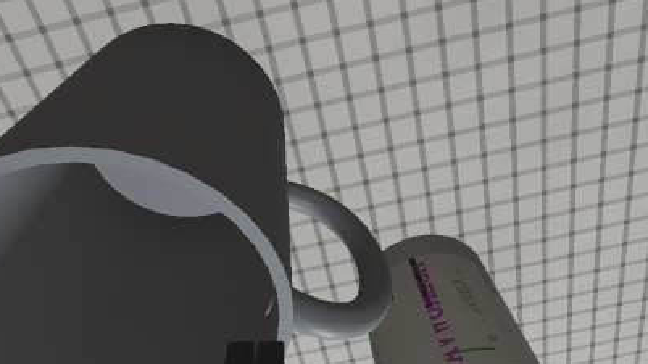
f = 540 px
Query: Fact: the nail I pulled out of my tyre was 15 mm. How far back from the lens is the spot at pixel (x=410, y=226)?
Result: Roughly 236 mm.
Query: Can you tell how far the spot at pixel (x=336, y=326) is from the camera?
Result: The depth is 136 mm.
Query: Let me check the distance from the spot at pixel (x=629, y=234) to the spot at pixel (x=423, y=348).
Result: It's about 127 mm.
